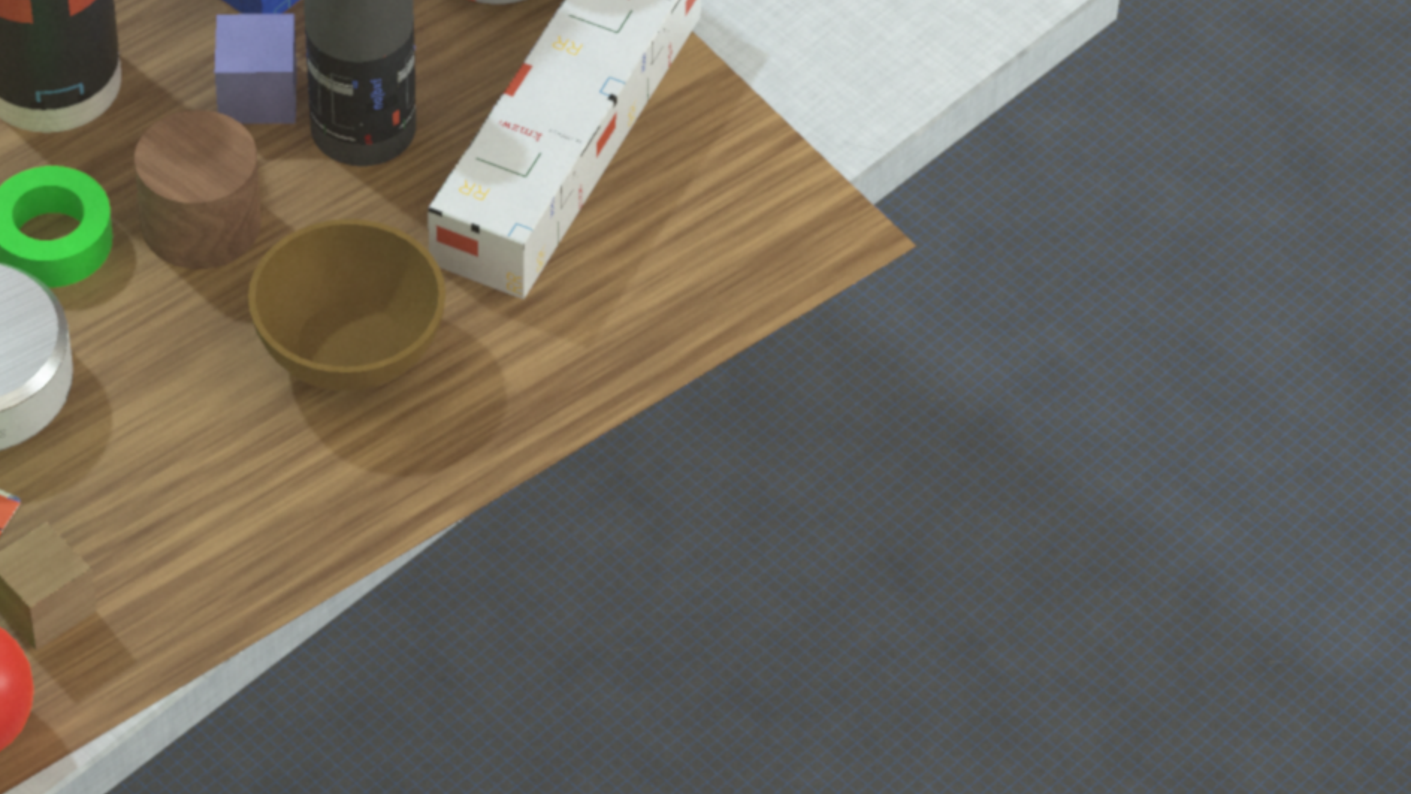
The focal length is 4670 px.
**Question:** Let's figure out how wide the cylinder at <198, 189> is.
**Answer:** 0.05 m

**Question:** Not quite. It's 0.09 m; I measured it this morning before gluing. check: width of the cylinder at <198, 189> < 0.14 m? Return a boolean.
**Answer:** True

